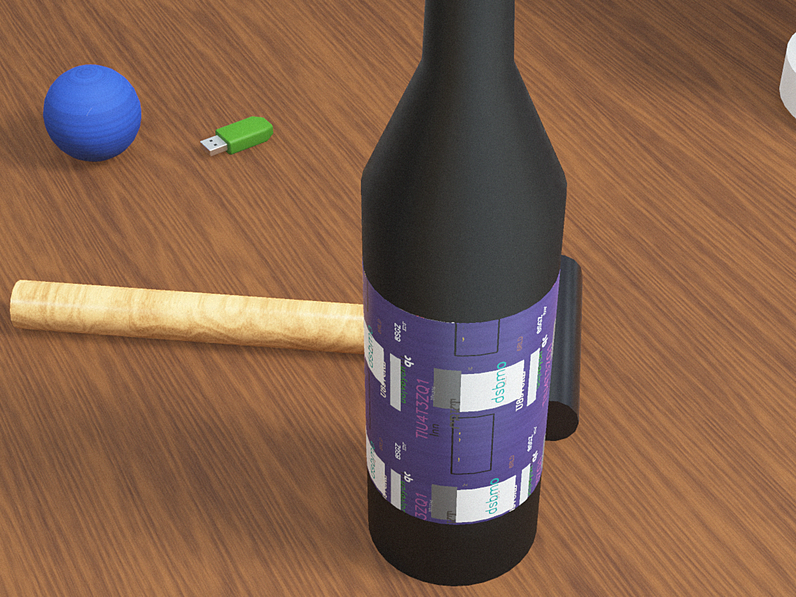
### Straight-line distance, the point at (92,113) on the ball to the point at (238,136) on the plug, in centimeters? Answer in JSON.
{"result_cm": 8.9}

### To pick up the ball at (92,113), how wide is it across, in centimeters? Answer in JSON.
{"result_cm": 5.5}

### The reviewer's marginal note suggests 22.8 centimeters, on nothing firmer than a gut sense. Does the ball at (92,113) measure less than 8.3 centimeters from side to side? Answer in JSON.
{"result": true}

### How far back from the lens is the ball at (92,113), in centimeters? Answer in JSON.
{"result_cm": 83.7}

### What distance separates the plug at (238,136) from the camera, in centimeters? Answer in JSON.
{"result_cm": 87.8}

